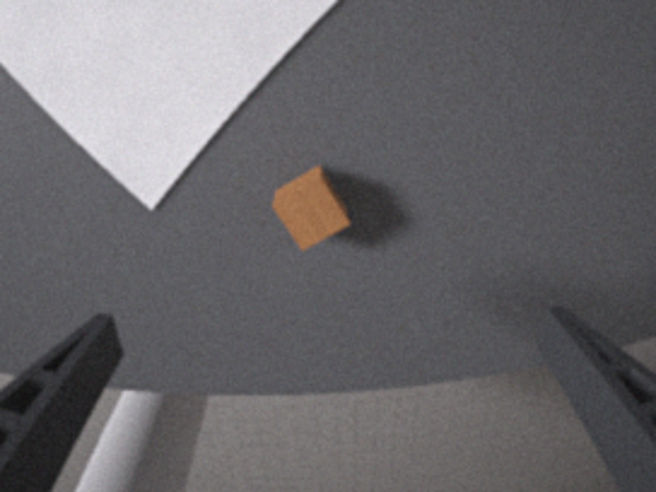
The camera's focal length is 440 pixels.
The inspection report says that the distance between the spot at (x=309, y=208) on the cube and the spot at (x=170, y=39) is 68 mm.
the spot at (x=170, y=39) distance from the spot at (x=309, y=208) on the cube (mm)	68
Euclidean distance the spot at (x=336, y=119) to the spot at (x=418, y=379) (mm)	109
